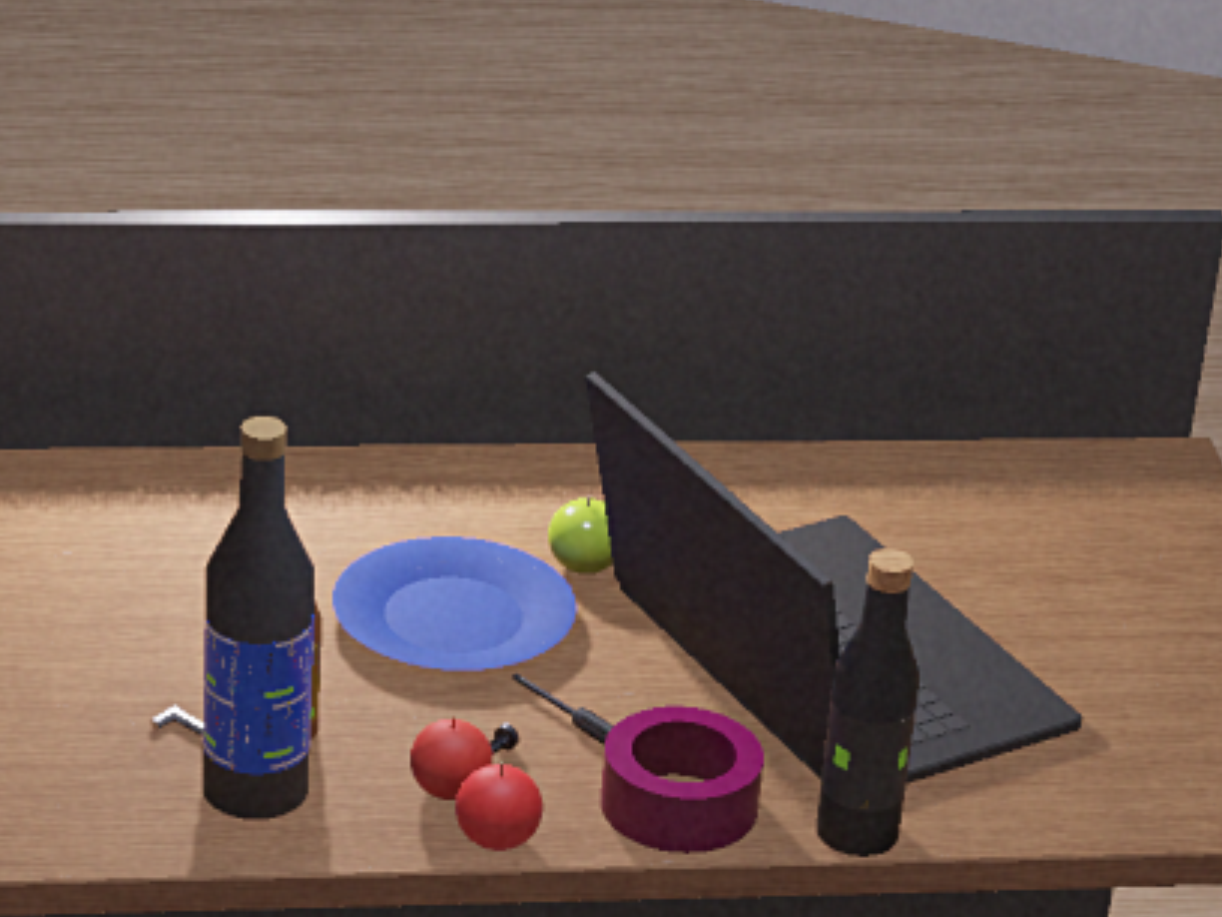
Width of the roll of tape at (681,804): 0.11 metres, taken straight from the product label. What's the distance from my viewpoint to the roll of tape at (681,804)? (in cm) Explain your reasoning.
Actual size ≈ 11.0 cm (as stated)
Opposite edges: (602, 773), (757, 786)
Size in the image = √((757 − 602)² + (786 − 773)²) = 156 px
Focal length ≈ 3930 px
Depth = focal length × actual size ÷ size in the image = 3930 × 11.0 ÷ 156 = 277.1 cm
